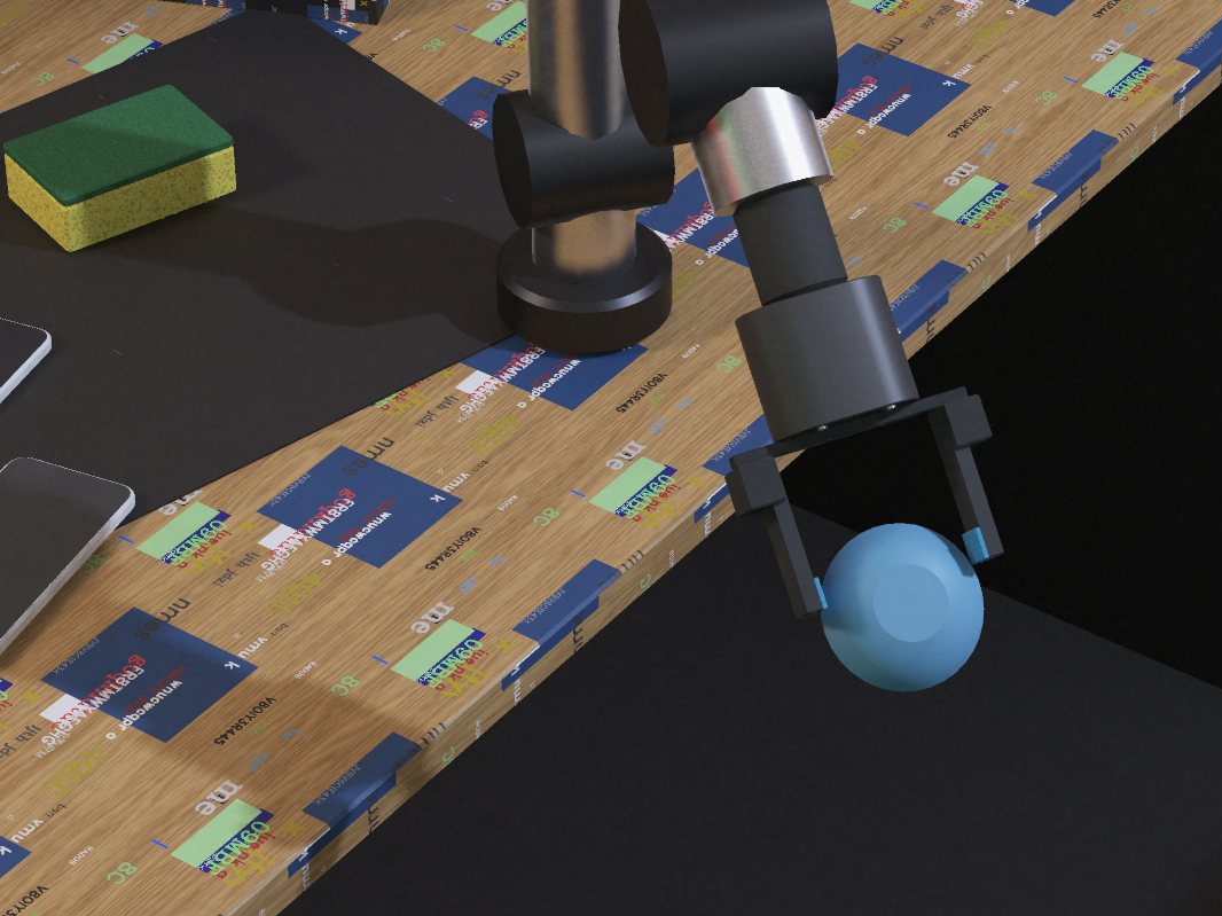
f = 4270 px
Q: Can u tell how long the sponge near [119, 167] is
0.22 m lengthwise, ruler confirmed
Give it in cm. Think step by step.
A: Real span = 22.0 cm (given)
Answer: 22.0 cm
